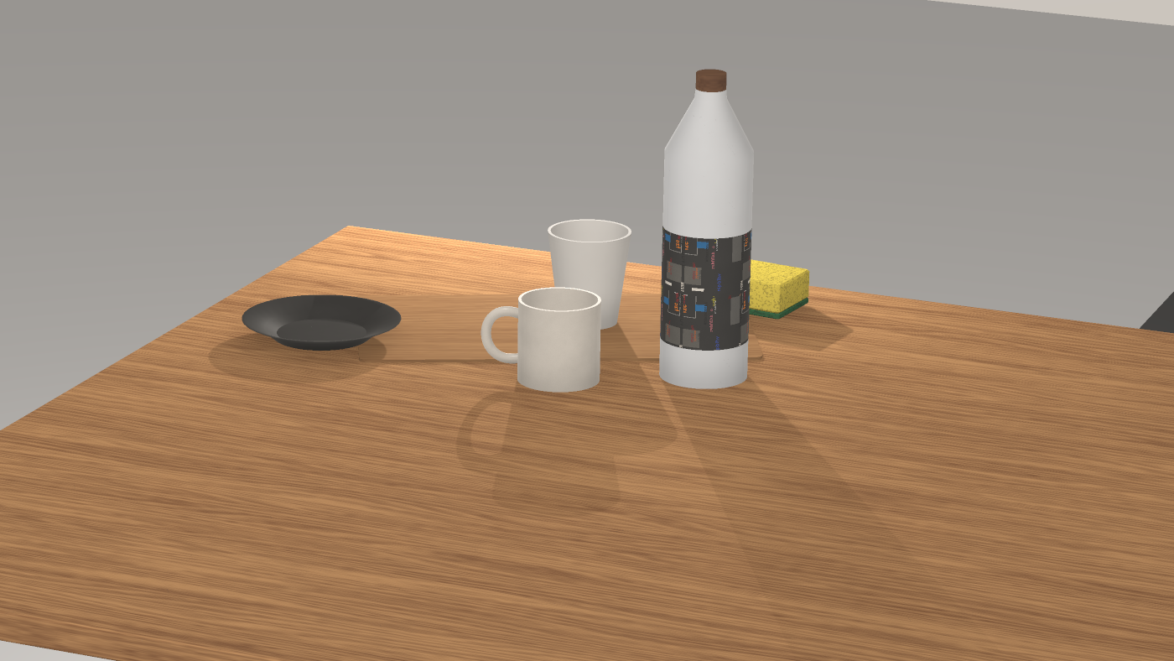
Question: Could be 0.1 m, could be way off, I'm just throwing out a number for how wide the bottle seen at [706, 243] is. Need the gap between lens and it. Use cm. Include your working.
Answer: Actual span ≈ 8.7 cm
Opposite edges: (662, 227), (750, 230)
Apparent span = √((750 − 662)² + (230 − 227)²) = 88 px
Focal length ≈ 4090 px
Depth = focal length × actual span / apparent span = 4090 × 8.7 / 88 = 404.4 cm
